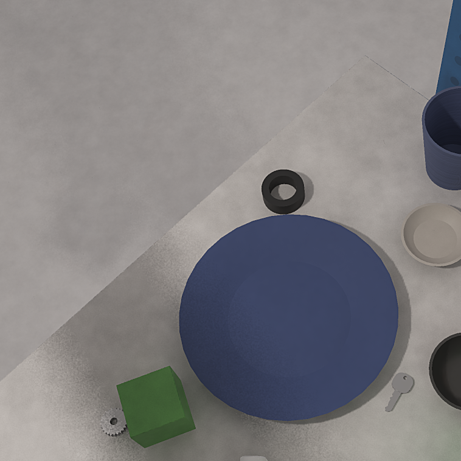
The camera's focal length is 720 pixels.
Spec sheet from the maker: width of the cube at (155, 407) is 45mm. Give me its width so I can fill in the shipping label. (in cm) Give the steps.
True size = 4.5 cm, as given
There's nothing to calculate: the width is 4.5 cm.
